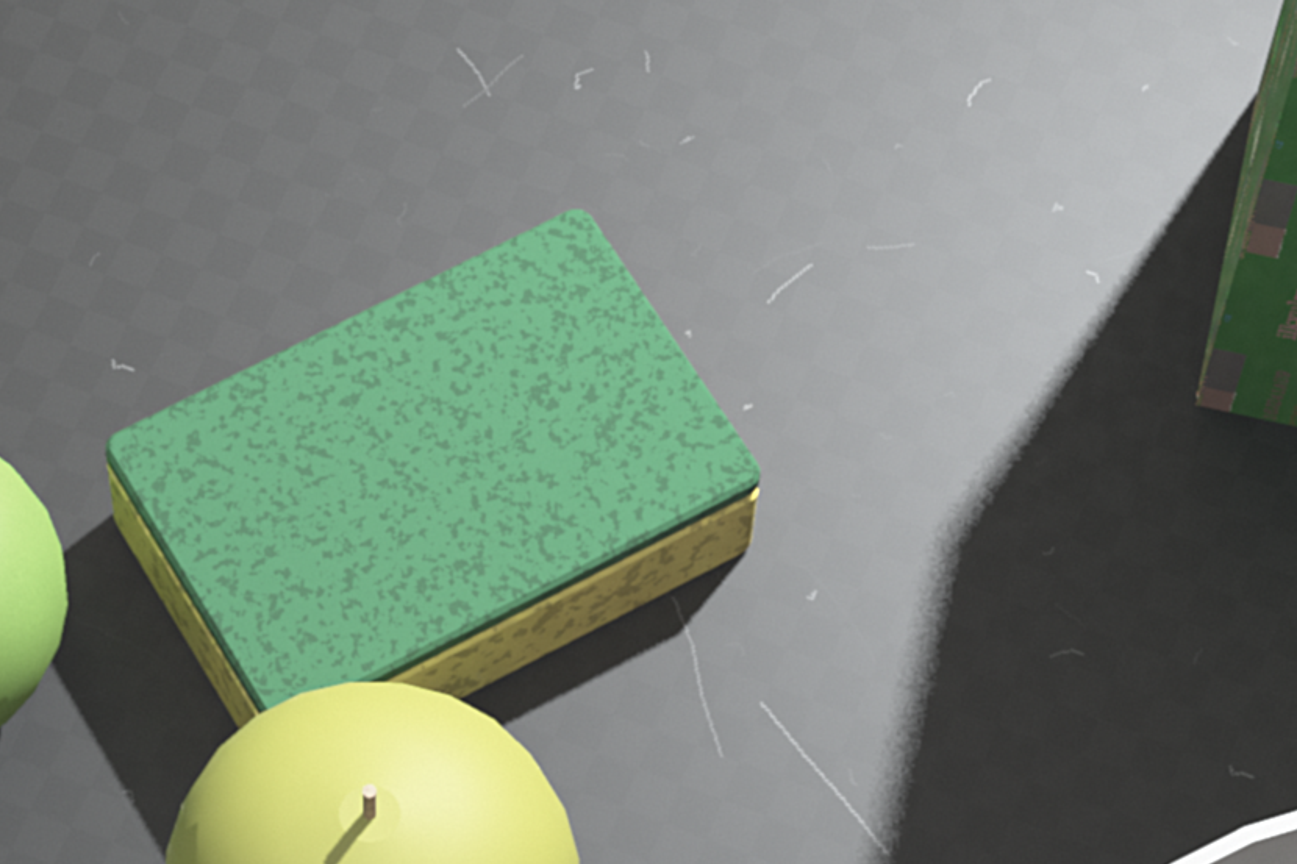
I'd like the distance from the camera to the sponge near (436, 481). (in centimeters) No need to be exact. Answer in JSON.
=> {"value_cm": 94}
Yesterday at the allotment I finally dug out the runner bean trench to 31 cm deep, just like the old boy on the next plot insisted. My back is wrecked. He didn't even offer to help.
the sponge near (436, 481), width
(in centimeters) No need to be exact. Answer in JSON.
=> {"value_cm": 8}
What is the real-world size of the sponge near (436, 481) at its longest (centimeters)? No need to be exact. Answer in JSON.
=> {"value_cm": 11}
